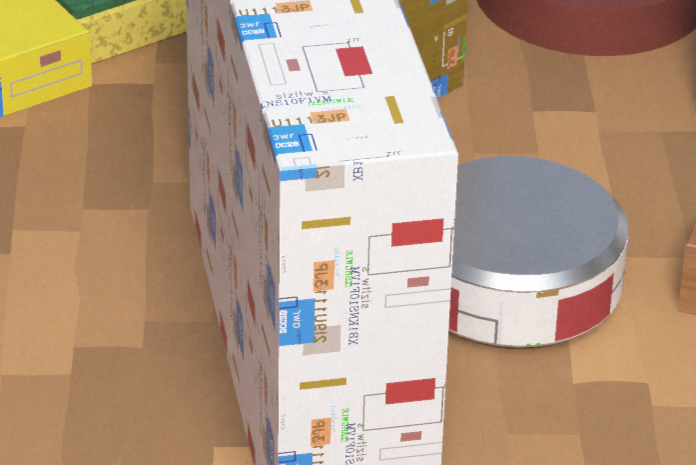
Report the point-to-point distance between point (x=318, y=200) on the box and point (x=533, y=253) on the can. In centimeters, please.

My estimate is 19.4cm.

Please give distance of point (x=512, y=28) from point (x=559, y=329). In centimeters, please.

Around 22cm.

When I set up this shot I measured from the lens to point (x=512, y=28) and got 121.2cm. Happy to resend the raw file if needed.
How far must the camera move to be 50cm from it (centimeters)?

Going by the figure you gave, it's 71.2cm.

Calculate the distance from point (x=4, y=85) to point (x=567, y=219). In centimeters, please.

I get 25.5cm.

